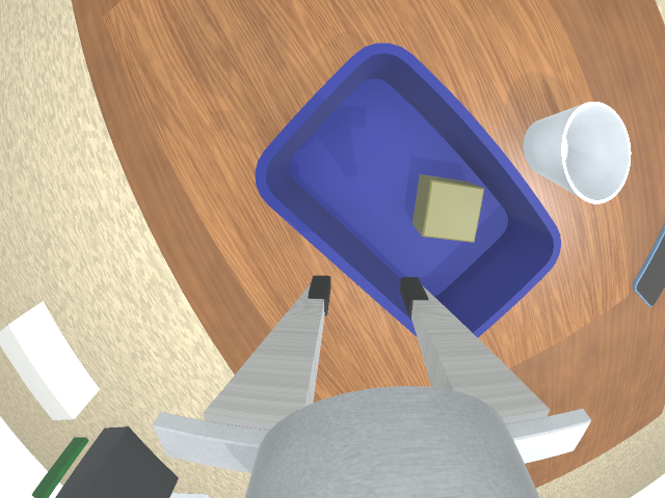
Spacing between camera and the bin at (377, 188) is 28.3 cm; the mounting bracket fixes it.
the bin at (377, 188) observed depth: 28.3 cm.
